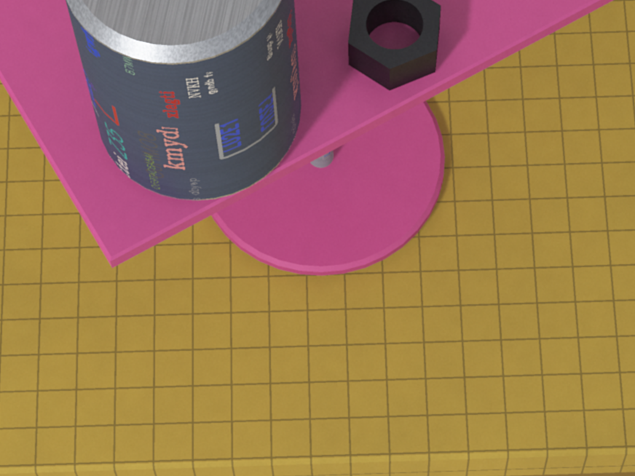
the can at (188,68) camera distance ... 68.3 cm
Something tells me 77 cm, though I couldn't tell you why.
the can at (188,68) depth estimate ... 68.3 cm
